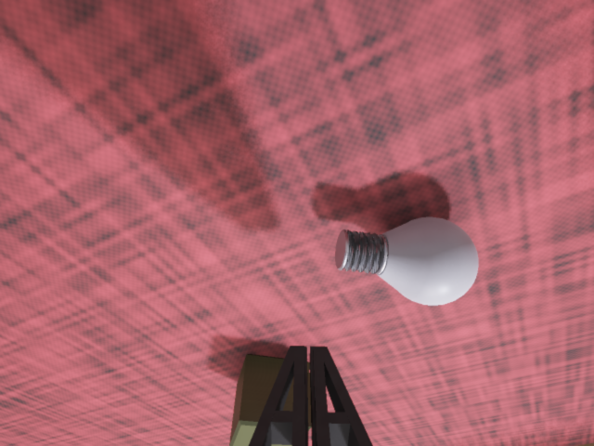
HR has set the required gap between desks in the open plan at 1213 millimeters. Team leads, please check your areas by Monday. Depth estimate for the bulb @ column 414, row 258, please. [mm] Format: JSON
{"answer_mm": 105}
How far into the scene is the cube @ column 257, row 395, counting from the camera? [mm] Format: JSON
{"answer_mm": 167}
